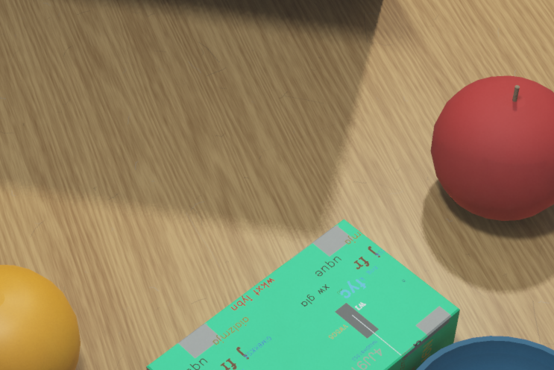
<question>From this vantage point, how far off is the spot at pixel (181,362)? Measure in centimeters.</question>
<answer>Approx. 74.8 centimetres.</answer>
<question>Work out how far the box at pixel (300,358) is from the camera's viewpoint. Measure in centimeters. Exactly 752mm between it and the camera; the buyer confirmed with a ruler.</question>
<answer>75.2 centimetres.</answer>
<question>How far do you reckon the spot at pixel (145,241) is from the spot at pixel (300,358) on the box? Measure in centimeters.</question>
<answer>Approx. 13.7 centimetres.</answer>
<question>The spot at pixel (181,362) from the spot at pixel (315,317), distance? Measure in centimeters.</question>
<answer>Approx. 7.3 centimetres.</answer>
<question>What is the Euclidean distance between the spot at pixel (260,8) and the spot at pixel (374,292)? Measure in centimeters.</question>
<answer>Approx. 26.5 centimetres.</answer>
